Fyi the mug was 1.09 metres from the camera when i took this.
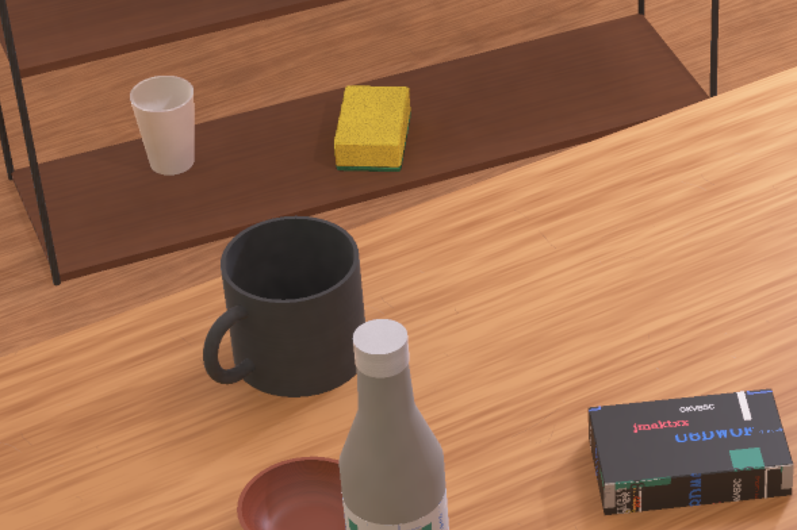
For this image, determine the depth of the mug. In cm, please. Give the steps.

Distance from the camera ~ 109.0 cm (as stated)
No estimate is needed, so the answer is 109.0 cm.
